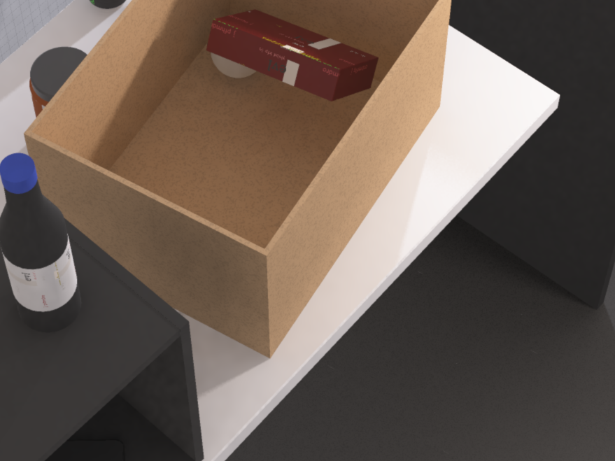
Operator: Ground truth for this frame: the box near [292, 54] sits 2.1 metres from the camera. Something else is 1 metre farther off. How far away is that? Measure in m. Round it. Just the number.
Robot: 3.1
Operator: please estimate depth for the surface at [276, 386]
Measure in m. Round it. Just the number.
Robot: 2.1
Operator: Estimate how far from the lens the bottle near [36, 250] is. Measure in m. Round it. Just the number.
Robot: 1.6
